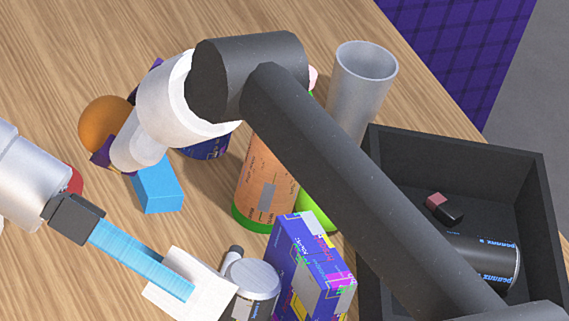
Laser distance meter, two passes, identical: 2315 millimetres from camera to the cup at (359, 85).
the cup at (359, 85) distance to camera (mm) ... 2315
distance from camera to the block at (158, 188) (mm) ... 2199
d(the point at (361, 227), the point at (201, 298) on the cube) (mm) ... 177
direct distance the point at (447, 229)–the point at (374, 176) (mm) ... 923
